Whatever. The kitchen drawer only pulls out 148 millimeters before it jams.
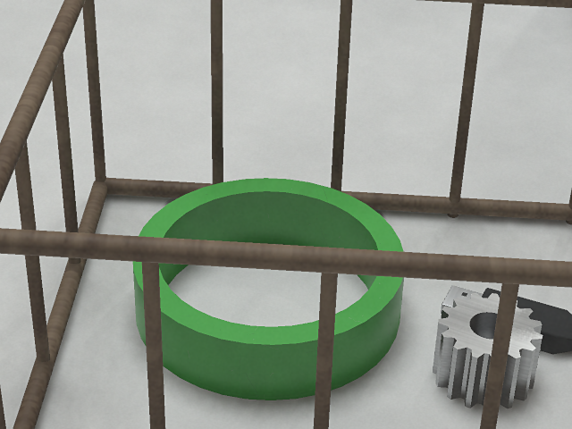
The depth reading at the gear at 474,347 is 418 millimeters.
